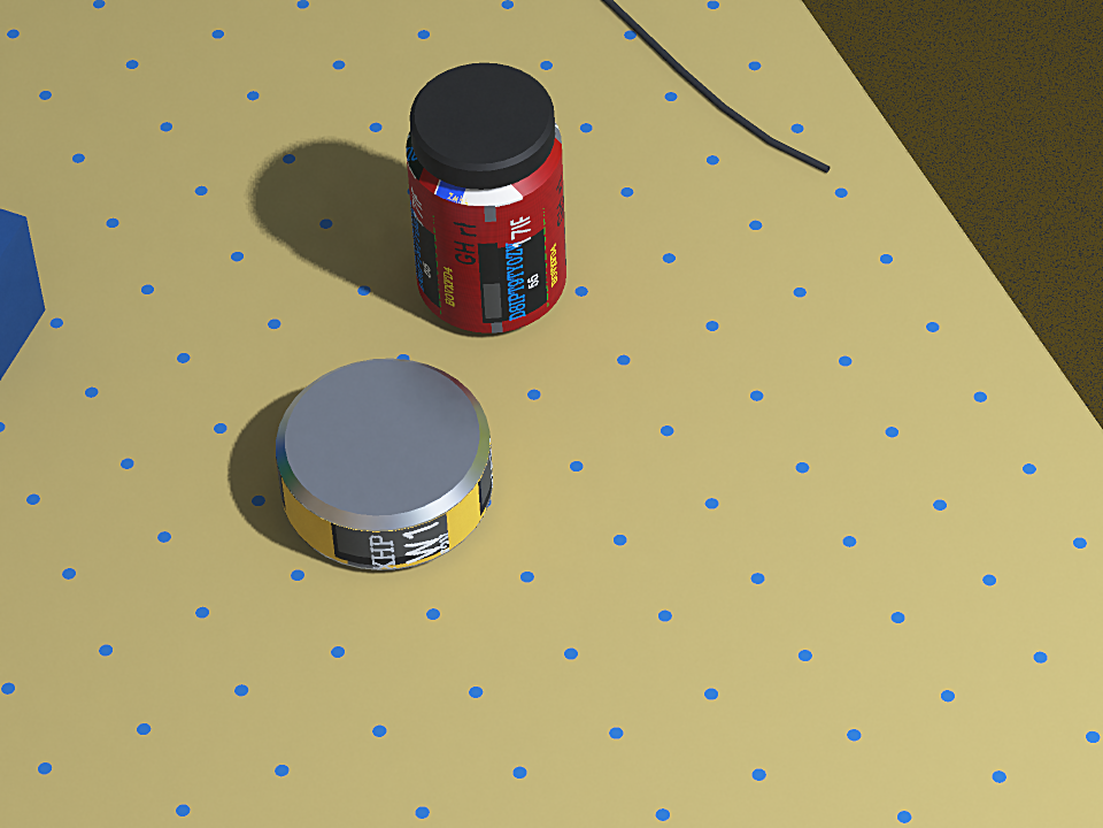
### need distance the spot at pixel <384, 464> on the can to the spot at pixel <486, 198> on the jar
Approx. 0.11 m

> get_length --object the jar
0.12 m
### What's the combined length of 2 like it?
0.24 m

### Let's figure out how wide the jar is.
Approx. 0.06 m

